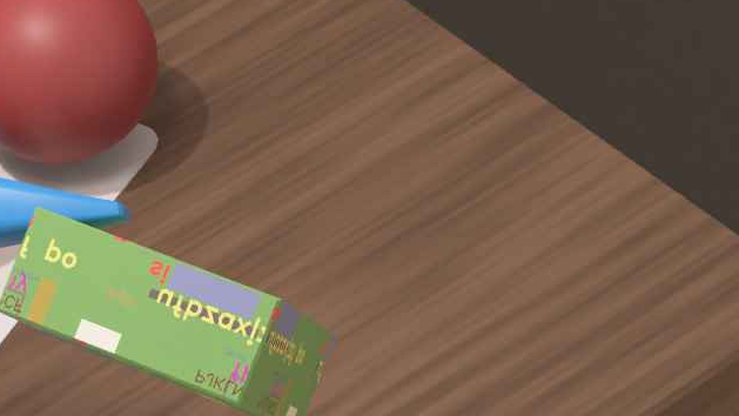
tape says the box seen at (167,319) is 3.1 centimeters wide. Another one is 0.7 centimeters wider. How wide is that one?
3.8 centimeters.

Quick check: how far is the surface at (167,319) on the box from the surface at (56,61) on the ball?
Roughly 22.8 centimeters.

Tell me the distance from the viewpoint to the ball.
Roughly 114.4 centimeters.

